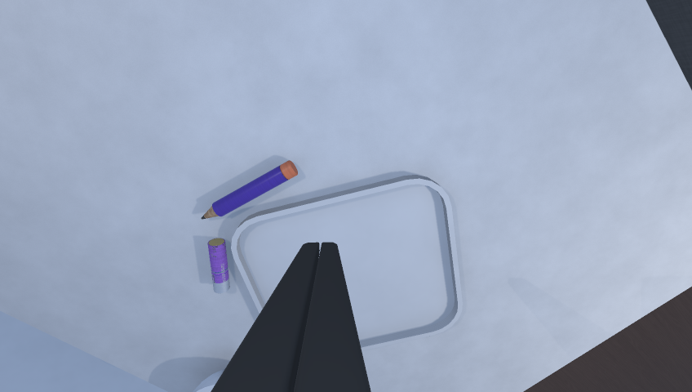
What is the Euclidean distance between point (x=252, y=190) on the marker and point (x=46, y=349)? 54 cm
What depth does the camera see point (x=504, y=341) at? 41.6 cm
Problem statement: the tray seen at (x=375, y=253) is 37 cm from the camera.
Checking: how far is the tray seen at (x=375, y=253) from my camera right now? 37 cm
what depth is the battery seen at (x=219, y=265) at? 34.7 cm
